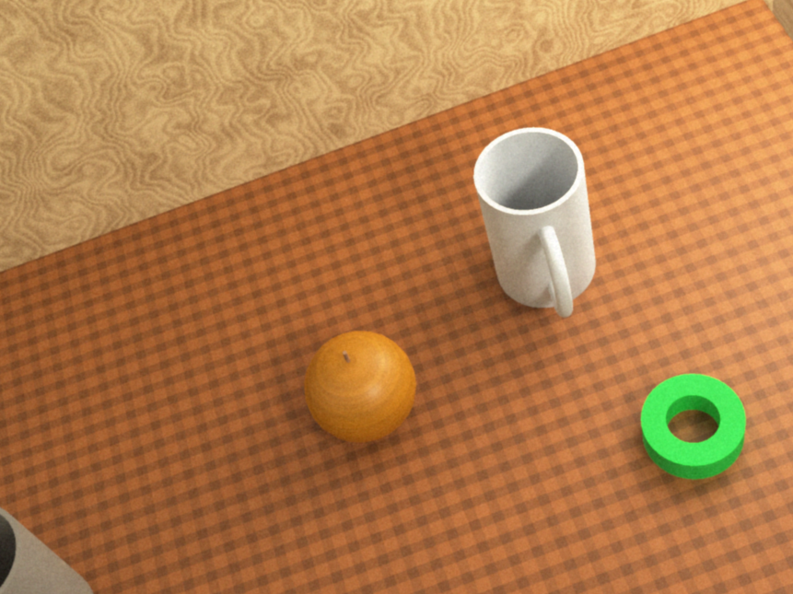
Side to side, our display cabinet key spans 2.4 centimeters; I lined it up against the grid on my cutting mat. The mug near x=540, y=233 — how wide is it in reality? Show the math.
Distance from the camera ≈ 77.4 cm
Edge pixels: (486, 230), (589, 217)
Apparent size = √((589 - 486)² + (230 - 217)²) = 104 px
Focal length ≈ 1250 px
True size = distance from the camera · apparent size / focal length = 77.4 · 104 / 1250 = 6.4 cm
